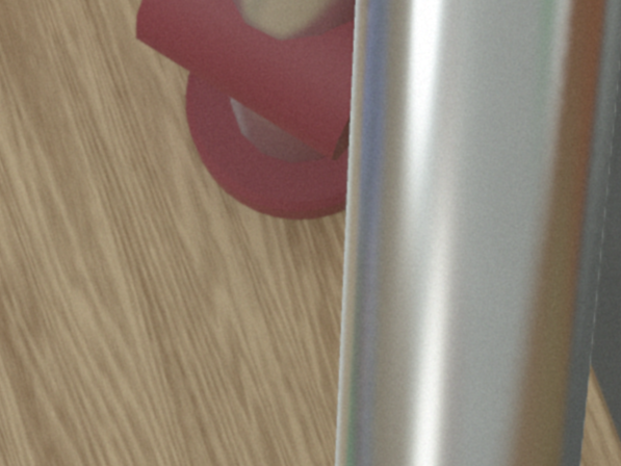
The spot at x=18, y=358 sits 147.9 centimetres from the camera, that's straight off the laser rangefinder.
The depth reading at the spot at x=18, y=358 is 147.9 centimetres.
